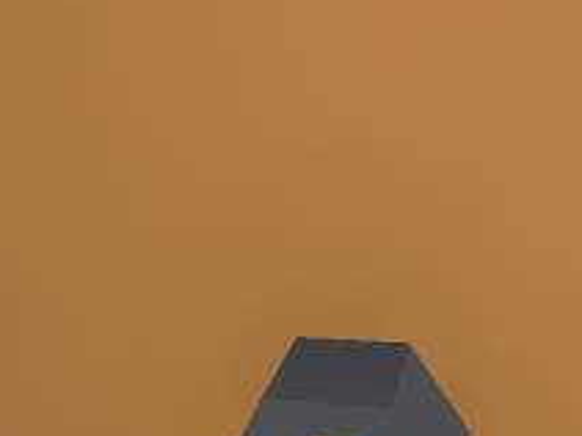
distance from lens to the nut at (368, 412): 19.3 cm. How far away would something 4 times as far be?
77.2 cm.
